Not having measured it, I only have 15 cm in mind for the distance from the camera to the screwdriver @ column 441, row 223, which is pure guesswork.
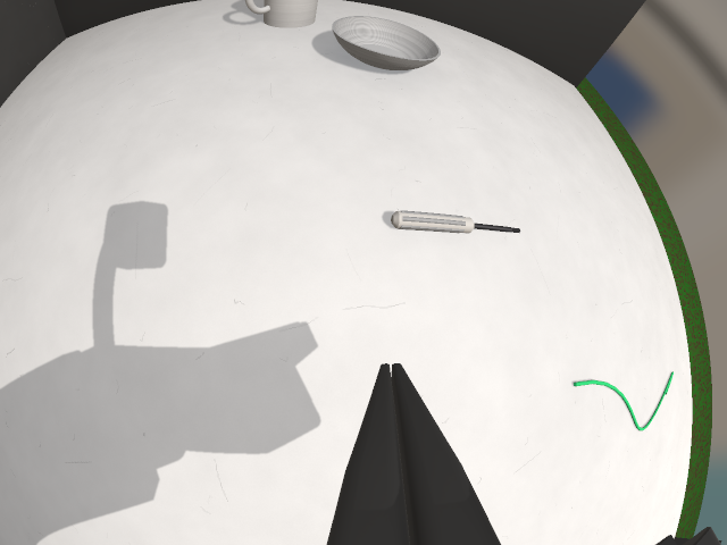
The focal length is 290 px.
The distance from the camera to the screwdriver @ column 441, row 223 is 18.9 cm.
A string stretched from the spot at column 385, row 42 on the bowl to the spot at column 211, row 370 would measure 40.5 cm.
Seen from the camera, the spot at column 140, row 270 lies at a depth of 14.4 cm.
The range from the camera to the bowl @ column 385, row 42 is 29.3 cm.
